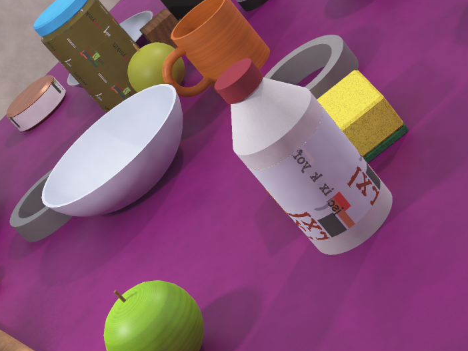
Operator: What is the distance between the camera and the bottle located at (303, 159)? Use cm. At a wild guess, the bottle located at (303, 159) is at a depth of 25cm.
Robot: 65.7
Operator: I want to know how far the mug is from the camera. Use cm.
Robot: 102.6
